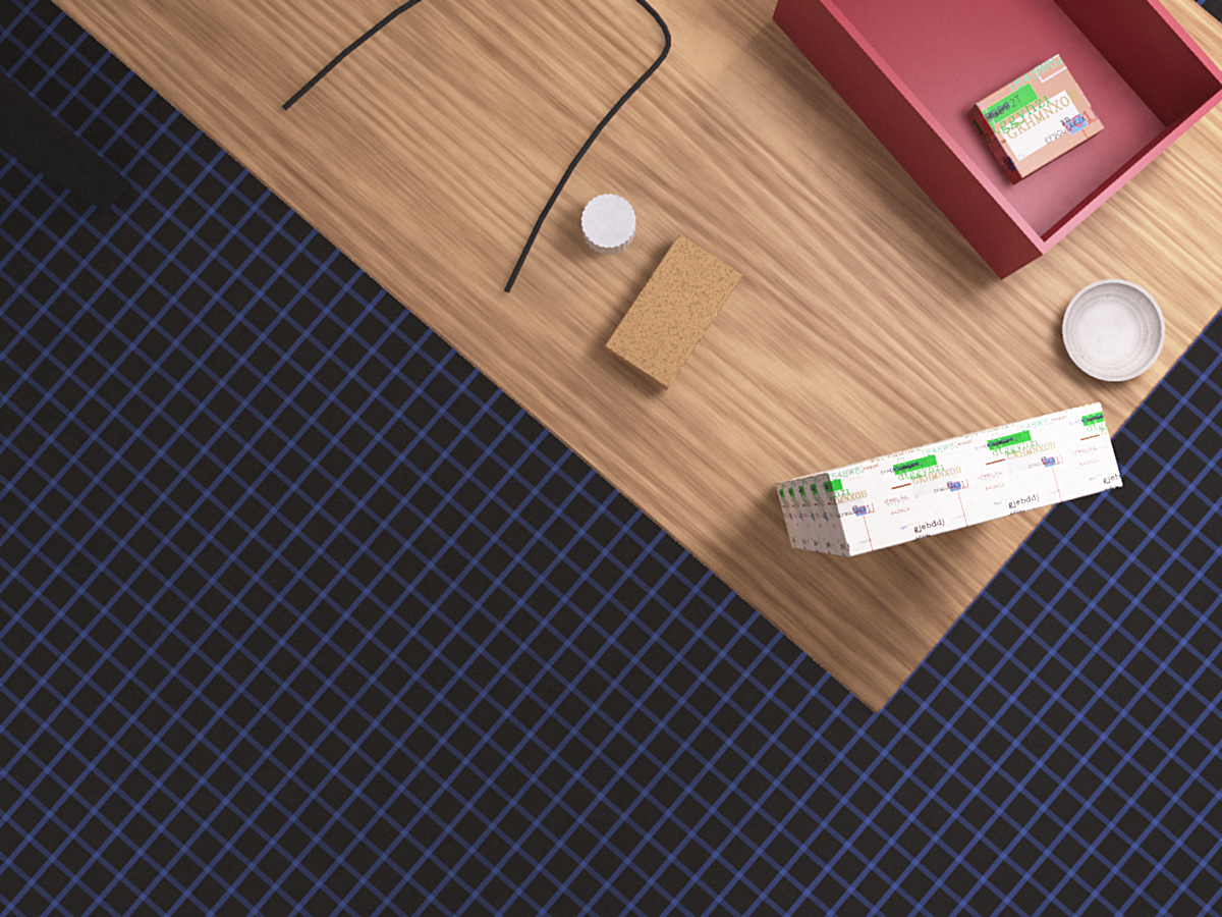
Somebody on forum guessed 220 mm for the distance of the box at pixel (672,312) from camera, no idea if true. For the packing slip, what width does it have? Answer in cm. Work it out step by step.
Depth ≈ 120.2 cm
Endpoints: (642, 291), (704, 332)
Apparent span = √((704 − 642)² + (332 − 291)²) = 74 px
Focal length ≈ 1430 px
Real span = depth × apparent span / focal length = 120.2 × 74 / 1430 = 6.2 cm
